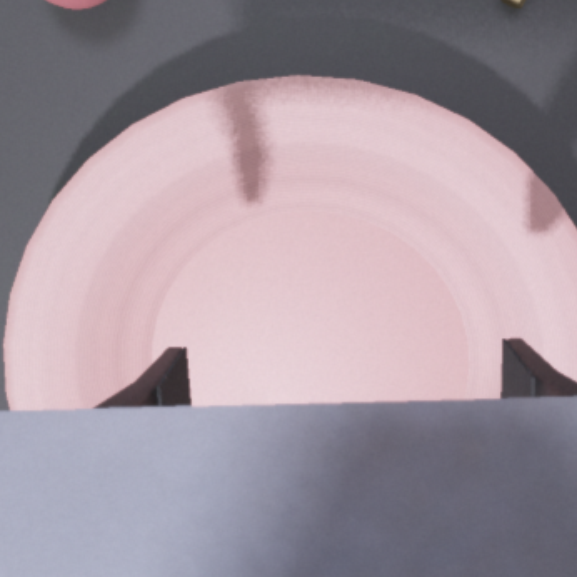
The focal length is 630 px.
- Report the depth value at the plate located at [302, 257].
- Around 22 cm.
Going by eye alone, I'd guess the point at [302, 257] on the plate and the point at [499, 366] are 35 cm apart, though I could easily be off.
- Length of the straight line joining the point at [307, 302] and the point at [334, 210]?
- Around 3 cm.
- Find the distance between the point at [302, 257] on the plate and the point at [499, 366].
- Around 8 cm.
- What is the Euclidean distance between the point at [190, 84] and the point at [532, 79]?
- Around 11 cm.
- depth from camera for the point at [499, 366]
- Around 22 cm.
